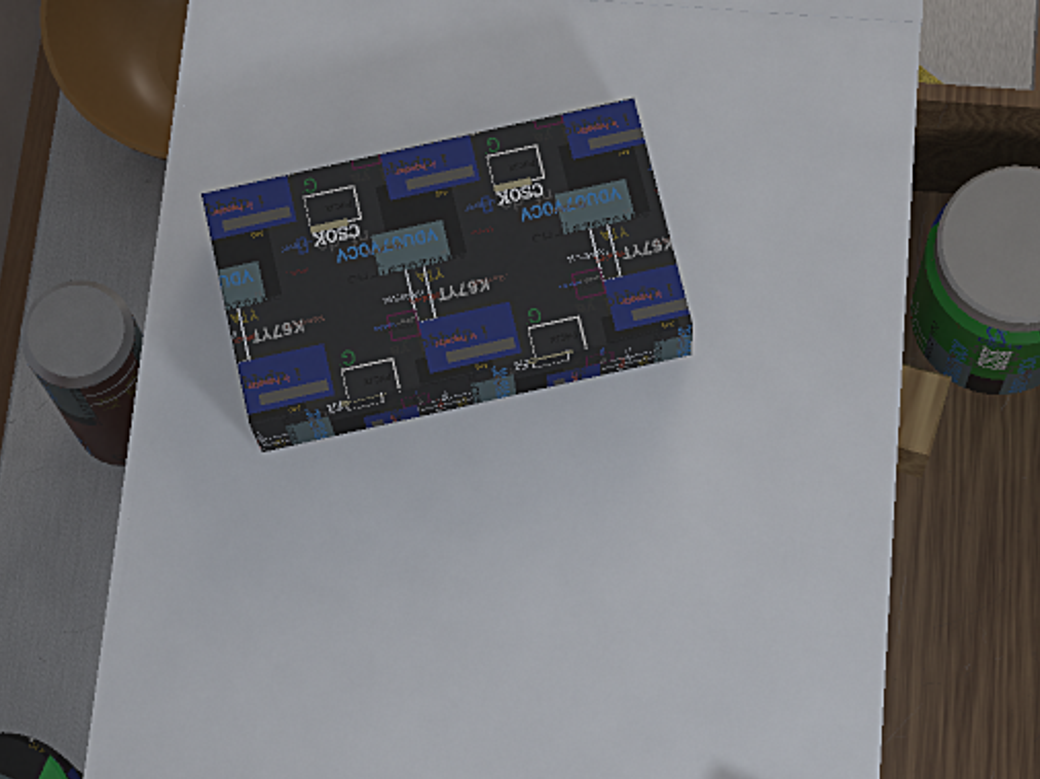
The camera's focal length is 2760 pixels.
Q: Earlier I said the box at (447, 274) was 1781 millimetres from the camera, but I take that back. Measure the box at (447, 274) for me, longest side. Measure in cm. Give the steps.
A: Depth ≈ 106.7 cm
Opposite edges: (228, 323), (667, 224)
Apparent size = √((667 − 228)² + (323 − 224)²) = 450 px
Actual size = depth × apparent size / focal length = 106.7 × 450 / 2760 = 17.4 cm
